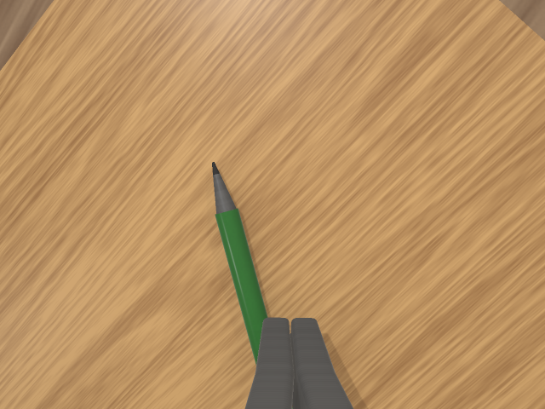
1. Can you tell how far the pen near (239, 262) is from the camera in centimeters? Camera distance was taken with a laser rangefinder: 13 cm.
13
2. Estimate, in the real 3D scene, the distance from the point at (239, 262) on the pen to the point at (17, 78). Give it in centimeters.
10.6
